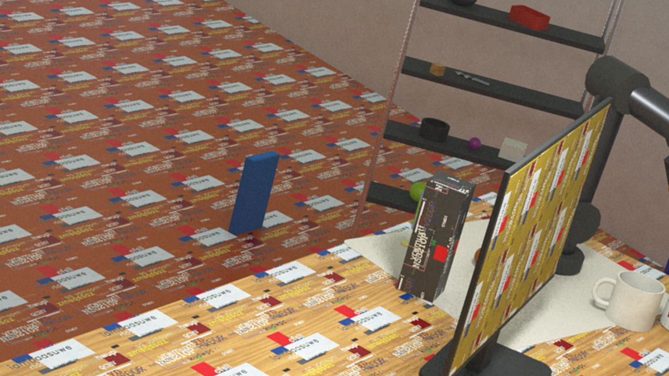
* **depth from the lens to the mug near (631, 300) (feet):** 9
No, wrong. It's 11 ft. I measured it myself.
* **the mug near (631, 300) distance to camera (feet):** 11
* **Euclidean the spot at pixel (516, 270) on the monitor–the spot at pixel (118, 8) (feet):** 20
